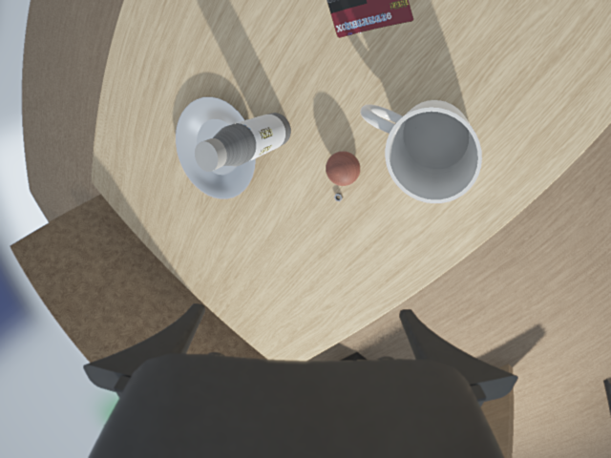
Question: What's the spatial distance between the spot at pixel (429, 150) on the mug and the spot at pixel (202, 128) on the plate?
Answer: 12.3 inches

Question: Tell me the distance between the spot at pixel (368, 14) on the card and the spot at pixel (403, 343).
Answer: 71.2 inches

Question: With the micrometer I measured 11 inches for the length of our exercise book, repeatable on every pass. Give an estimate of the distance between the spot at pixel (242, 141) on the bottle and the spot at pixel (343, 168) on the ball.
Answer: 4.3 inches

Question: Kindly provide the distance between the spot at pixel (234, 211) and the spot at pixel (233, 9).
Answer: 11.8 inches

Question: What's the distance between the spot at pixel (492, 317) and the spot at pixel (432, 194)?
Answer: 59.7 inches

